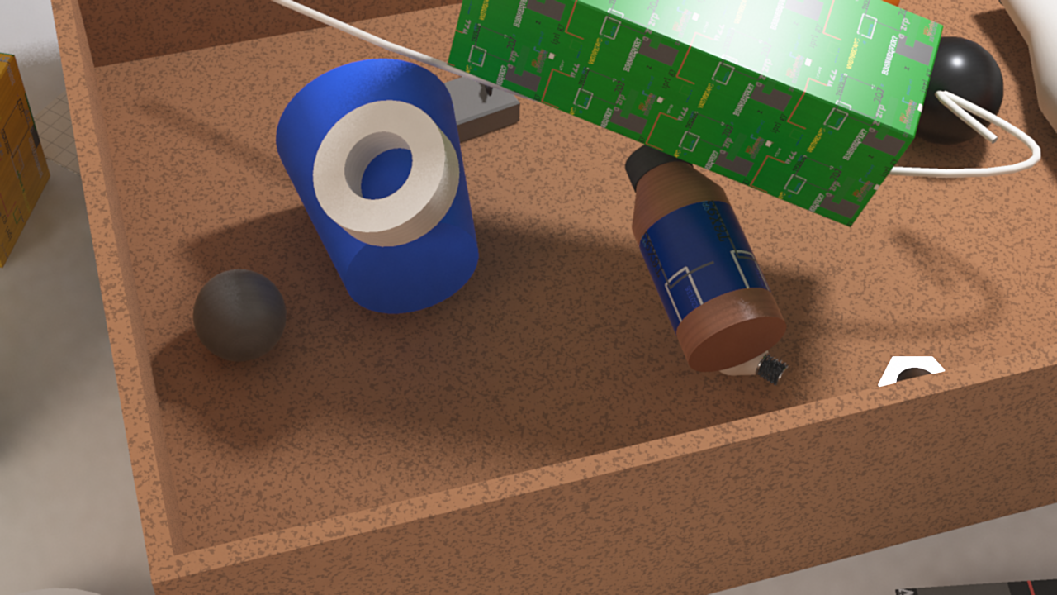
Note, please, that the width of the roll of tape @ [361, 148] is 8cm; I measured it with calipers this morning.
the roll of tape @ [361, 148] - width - 8cm.
